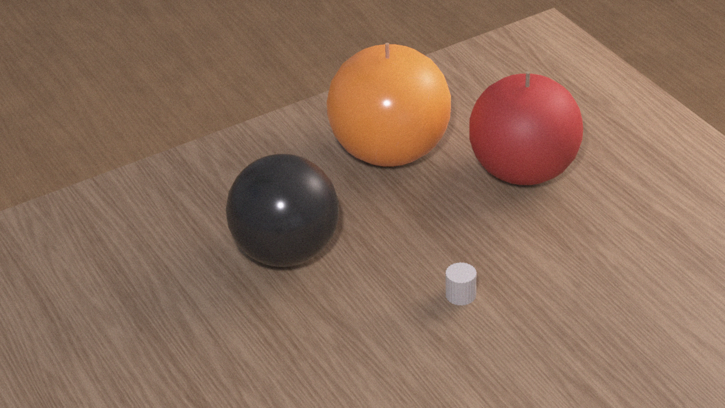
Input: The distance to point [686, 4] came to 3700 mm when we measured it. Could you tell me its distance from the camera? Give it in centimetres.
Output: 370 cm
